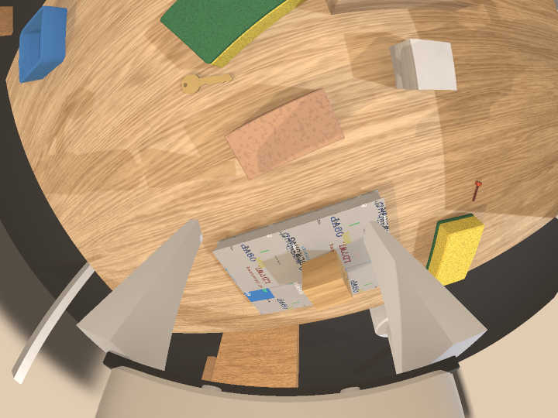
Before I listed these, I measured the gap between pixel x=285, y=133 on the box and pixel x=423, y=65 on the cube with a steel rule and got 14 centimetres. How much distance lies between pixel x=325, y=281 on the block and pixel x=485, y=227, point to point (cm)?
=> Roughly 31 centimetres.
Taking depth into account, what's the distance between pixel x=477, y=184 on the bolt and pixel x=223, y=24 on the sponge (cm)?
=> Roughly 35 centimetres.
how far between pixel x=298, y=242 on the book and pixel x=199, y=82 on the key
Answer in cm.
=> Roughly 21 centimetres.
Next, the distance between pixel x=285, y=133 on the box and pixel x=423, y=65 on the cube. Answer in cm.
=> 14 centimetres.
